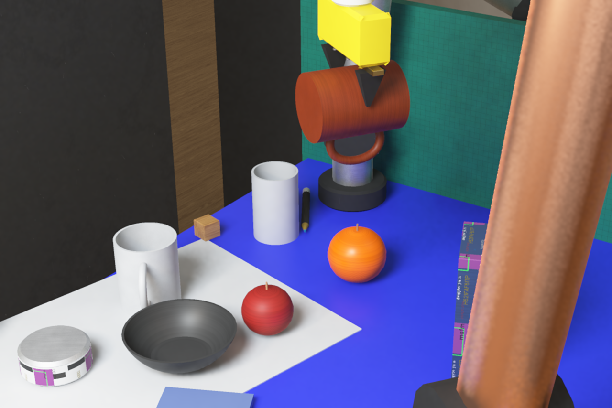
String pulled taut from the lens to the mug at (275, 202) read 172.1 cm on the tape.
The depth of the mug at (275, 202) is 172.1 cm.
